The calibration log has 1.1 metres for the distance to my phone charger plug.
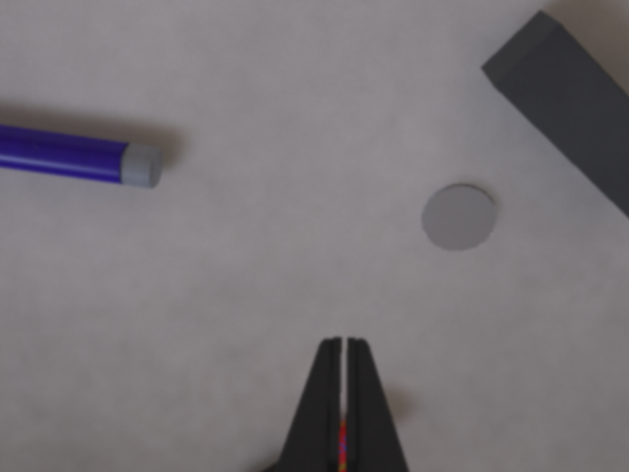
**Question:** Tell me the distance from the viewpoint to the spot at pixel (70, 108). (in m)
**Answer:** 0.194 metres

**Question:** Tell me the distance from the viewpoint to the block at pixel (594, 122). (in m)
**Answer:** 0.167 metres

